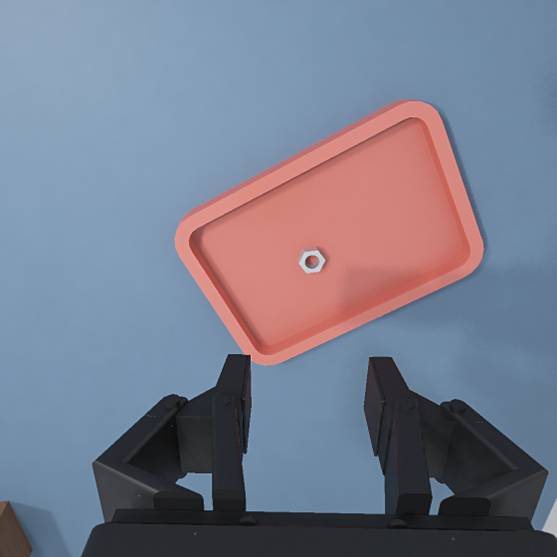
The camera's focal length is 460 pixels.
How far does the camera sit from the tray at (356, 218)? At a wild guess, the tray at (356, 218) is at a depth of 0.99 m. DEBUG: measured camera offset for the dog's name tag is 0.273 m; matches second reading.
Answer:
Roughly 0.255 m
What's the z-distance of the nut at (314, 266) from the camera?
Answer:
Roughly 0.261 m
